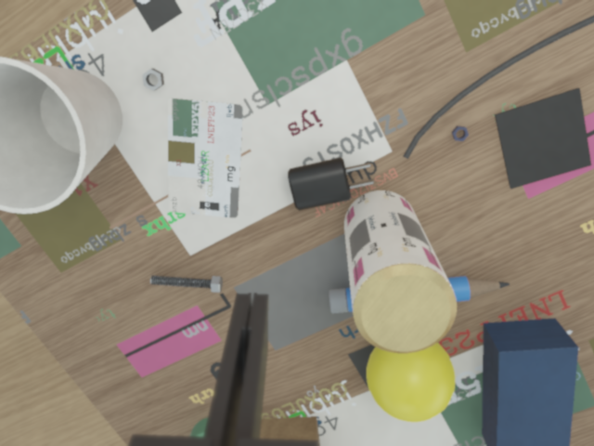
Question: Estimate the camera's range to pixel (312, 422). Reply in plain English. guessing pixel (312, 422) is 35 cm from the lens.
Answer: Approximately 44.4 cm.

